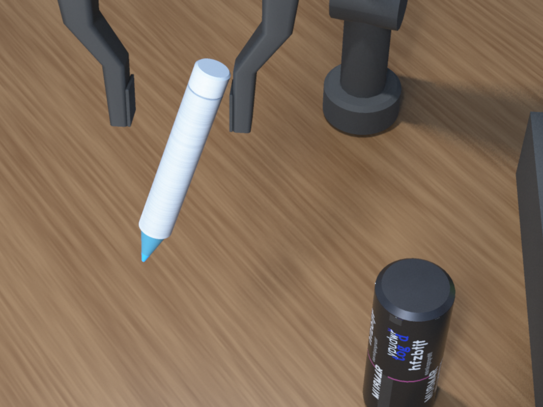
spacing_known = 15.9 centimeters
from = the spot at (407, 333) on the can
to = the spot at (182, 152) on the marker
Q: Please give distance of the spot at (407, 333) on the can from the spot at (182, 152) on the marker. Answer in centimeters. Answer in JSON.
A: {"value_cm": 15.9}
